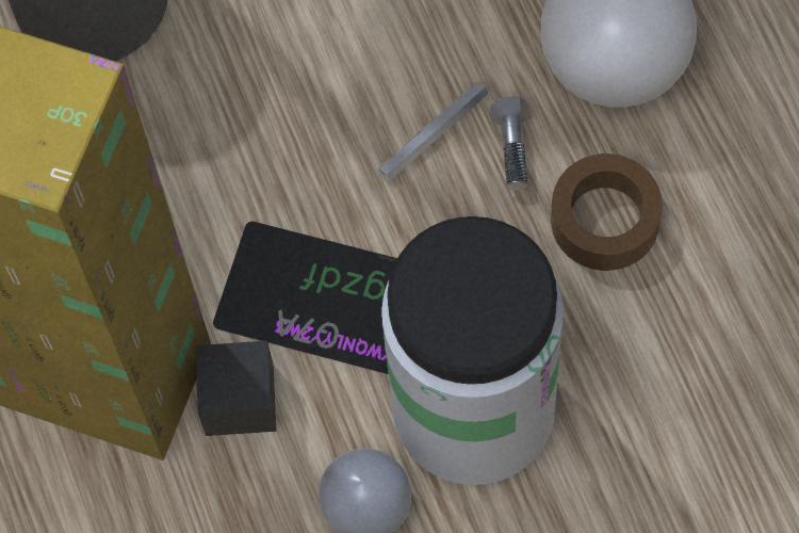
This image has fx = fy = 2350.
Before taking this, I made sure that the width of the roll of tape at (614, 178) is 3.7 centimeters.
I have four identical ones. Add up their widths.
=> 14.8 centimeters
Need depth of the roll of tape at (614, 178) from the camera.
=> 81.6 centimeters
